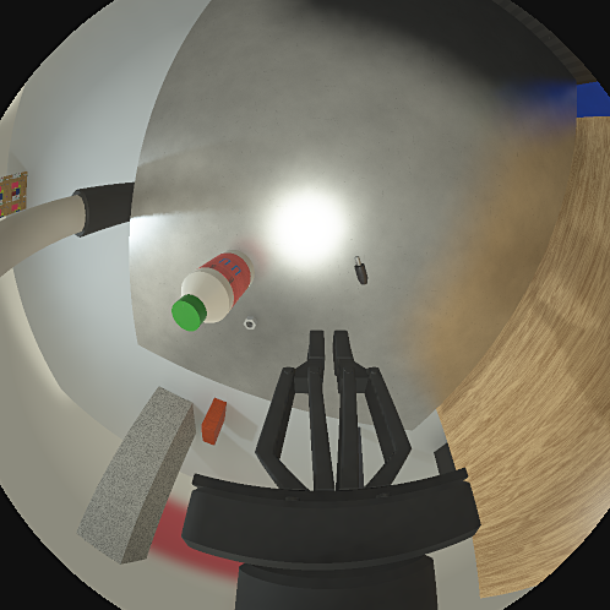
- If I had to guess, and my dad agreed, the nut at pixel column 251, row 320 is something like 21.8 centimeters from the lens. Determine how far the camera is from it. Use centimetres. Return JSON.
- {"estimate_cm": 29.7}
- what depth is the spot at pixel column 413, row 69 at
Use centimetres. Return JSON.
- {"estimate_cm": 13.1}
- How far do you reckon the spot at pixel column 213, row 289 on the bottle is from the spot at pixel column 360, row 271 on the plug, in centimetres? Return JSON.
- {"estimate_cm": 15.7}
